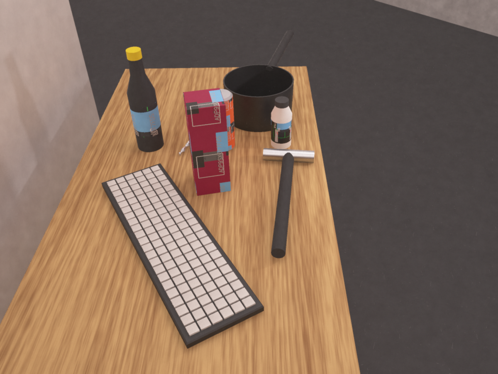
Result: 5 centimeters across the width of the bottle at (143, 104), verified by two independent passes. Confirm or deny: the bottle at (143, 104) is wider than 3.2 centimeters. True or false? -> true
